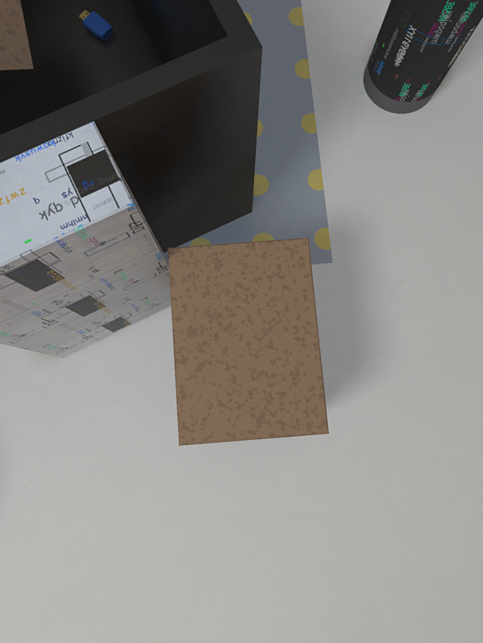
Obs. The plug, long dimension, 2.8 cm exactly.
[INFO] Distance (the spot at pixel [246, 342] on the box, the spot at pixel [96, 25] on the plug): 28.7 cm
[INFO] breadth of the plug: 1.4 cm
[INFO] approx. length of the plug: 2.8 cm
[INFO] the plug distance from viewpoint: 36.8 cm
